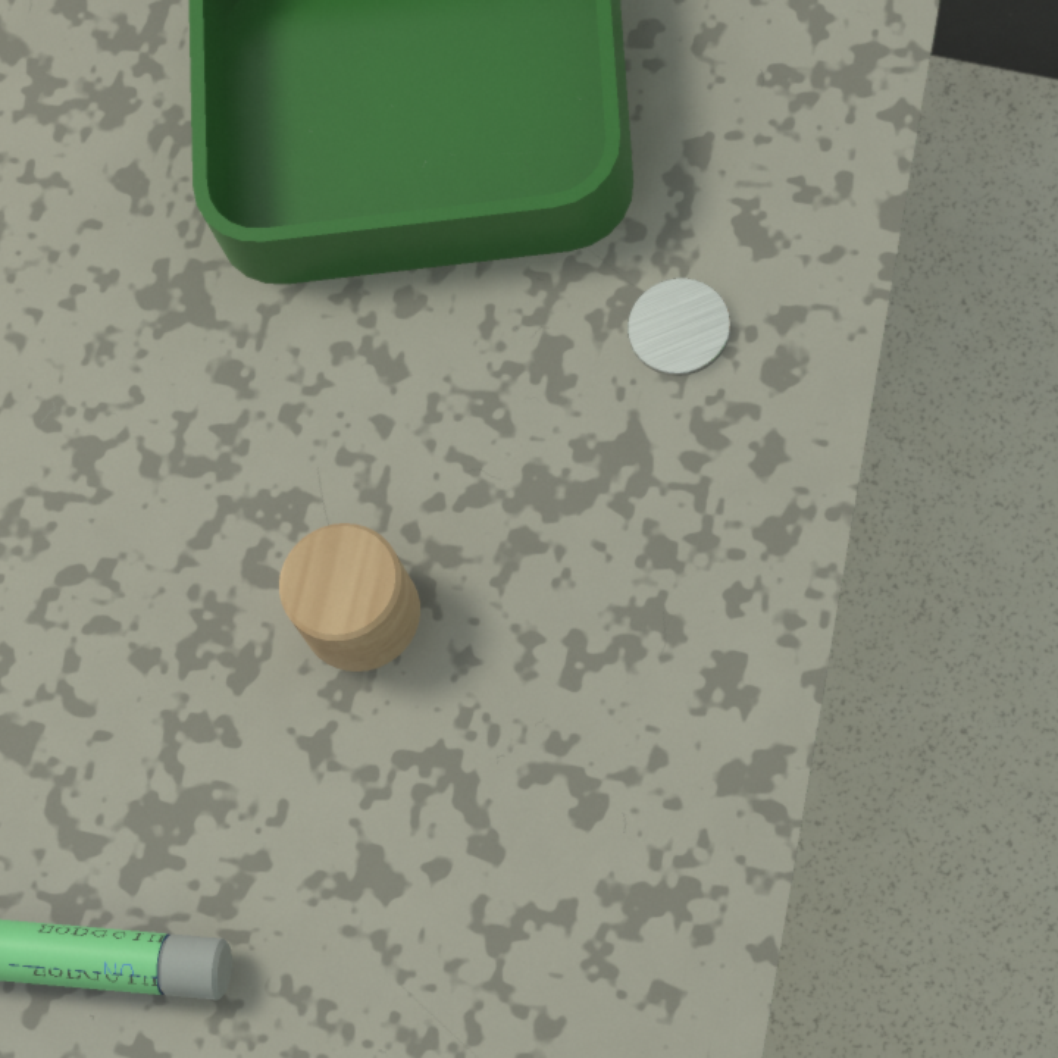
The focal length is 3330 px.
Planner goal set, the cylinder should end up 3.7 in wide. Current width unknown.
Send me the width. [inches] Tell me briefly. Maybe 1.1 in.
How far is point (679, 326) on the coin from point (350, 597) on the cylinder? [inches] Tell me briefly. Estimated: 4.1 in.
